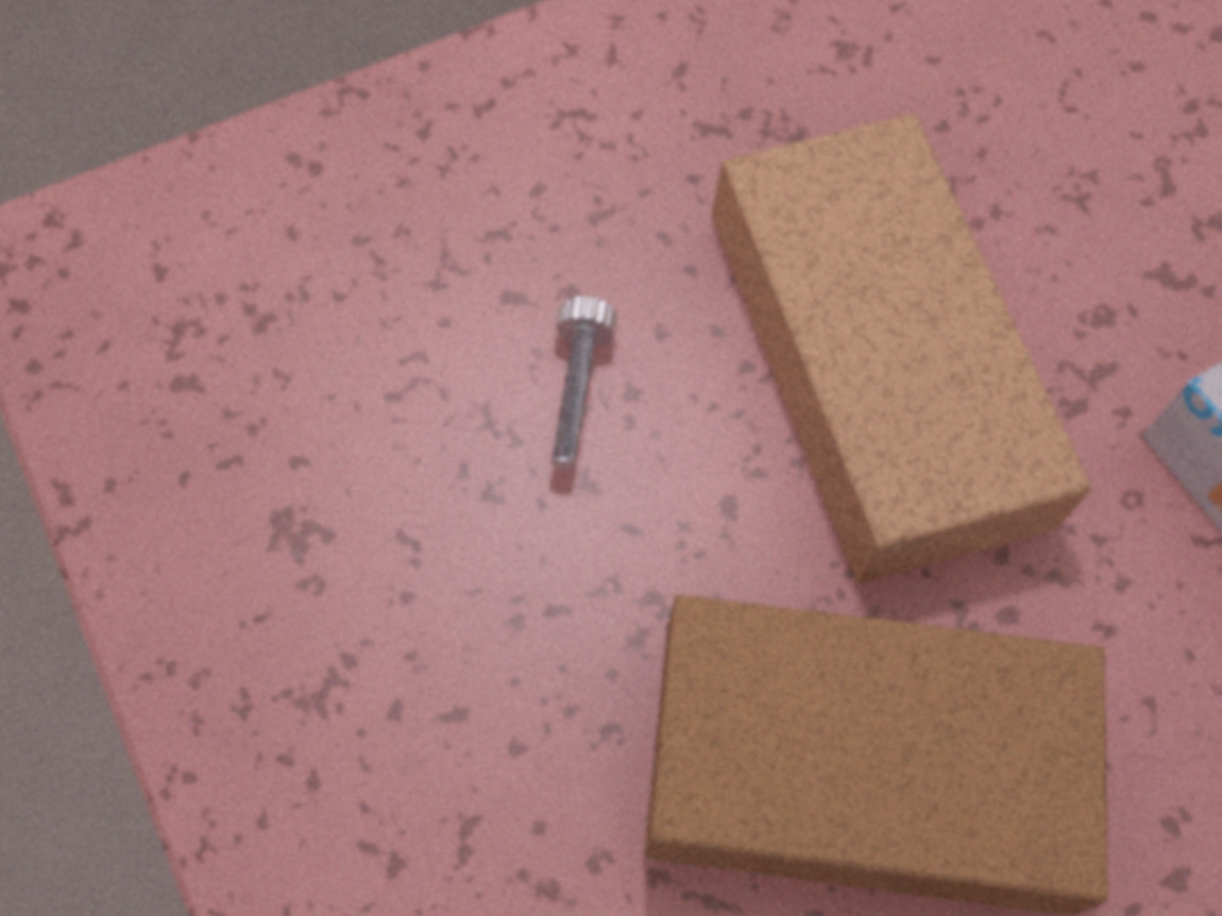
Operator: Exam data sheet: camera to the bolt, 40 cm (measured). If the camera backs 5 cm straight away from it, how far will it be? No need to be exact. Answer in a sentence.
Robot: It works out to 45 cm.
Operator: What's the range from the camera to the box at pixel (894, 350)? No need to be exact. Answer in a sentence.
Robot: Seen from the camera, the box at pixel (894, 350) lies at a depth of 38 cm.
